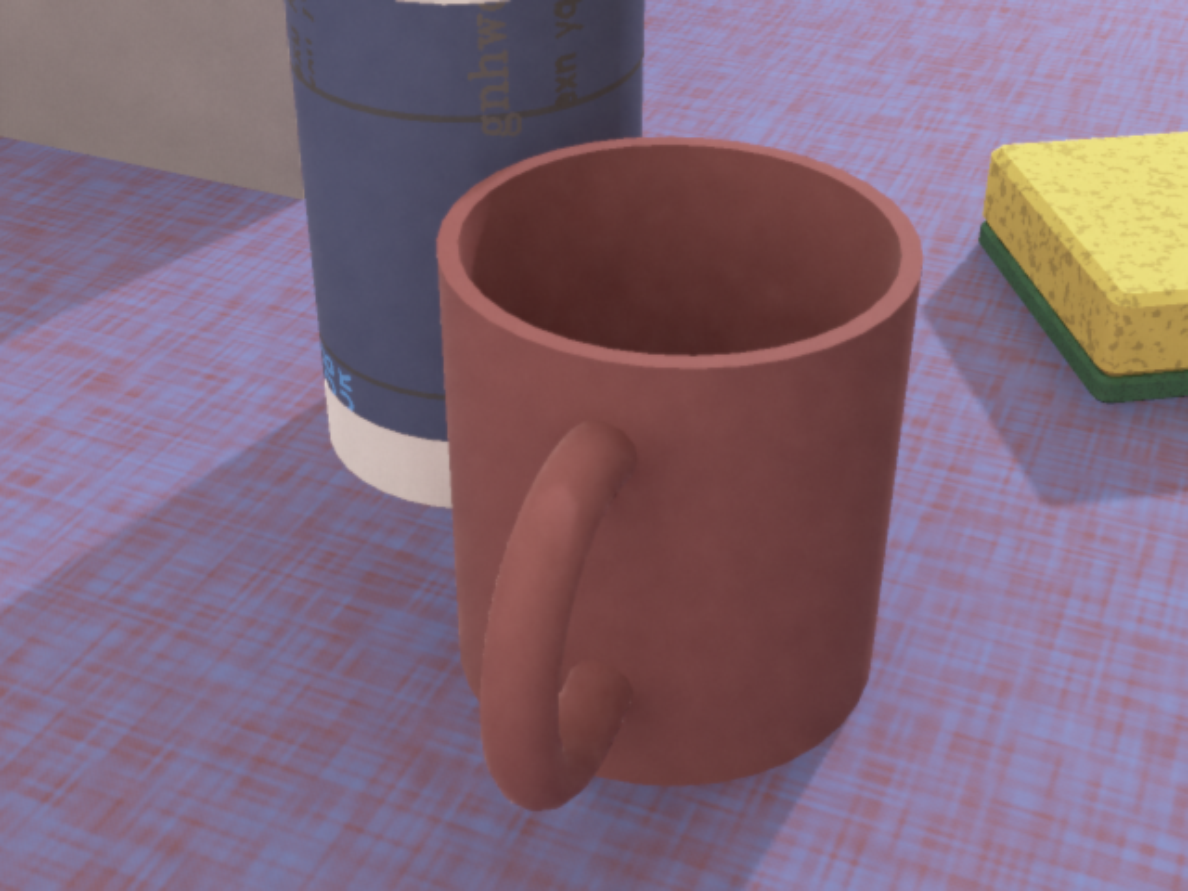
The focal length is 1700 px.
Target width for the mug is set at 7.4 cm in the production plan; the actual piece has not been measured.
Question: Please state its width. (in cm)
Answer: around 6.5 cm

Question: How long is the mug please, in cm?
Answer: around 10.1 cm

